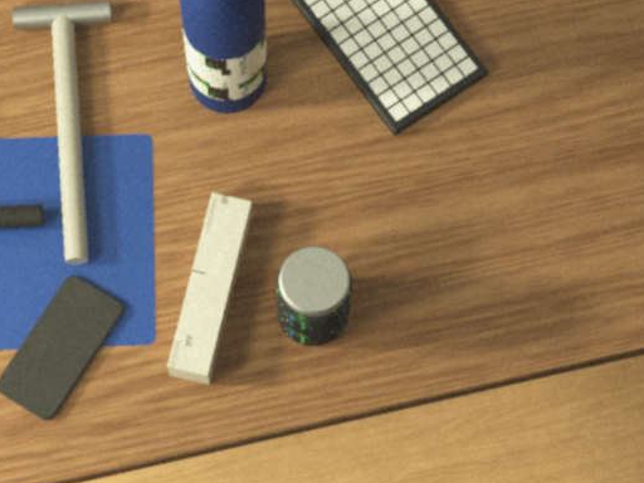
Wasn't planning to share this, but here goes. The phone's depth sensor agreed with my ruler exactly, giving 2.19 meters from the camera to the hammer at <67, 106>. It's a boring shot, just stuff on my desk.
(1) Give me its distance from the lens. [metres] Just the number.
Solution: 2.19
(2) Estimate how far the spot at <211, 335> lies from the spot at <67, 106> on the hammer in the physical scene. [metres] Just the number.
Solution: 0.31
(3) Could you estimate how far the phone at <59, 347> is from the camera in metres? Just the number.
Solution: 2.13
